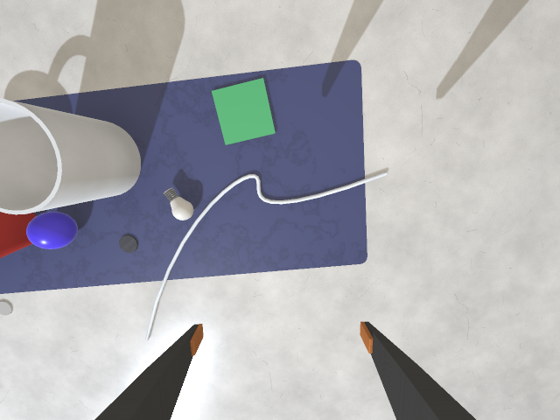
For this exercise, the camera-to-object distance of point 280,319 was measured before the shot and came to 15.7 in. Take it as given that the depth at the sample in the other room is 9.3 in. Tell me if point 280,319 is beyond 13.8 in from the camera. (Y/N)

Y.

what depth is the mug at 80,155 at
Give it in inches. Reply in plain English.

The camera is separated from the mug at 80,155 by 9.8 in.

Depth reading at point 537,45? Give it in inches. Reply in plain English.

Point 537,45 is at a depth of 12.2 in.

